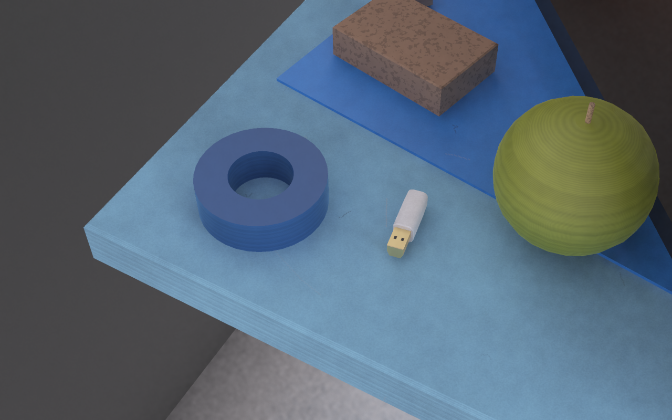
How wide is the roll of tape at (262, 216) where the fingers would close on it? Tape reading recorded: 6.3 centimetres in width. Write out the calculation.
Physical span ≈ 6.3 cm, as given
No estimate is needed, so the answer is 6.3 cm.
